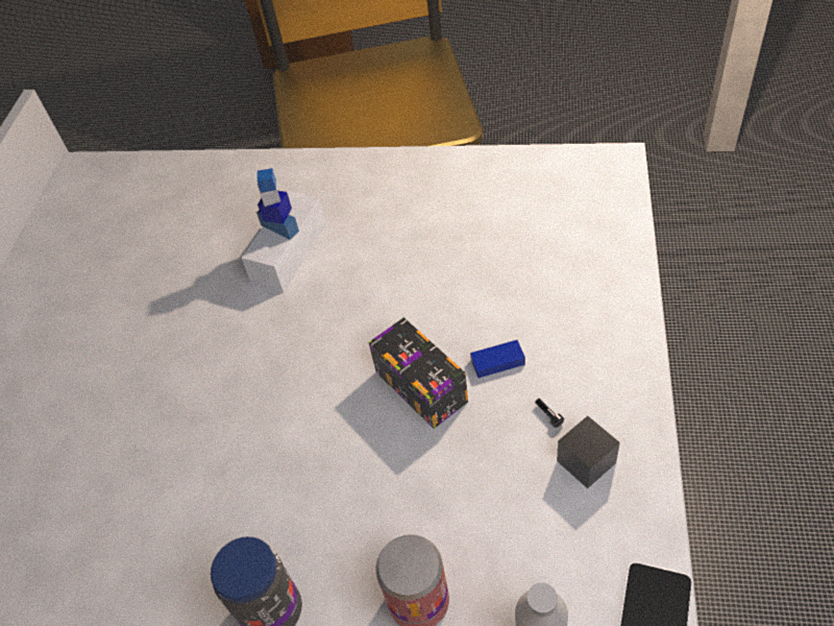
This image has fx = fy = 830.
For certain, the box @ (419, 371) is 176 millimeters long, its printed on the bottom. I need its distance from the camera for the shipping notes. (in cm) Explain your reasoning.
Physical size ≈ 17.6 cm (as stated)
Edge pixels: (380, 333), (458, 409)
Apparent size = √((458 - 380)² + (409 - 333)²) = 109 px
Distance from the camera = focal length · physical size / apparent size = 830 · 17.6 / 109 = 134.0 cm
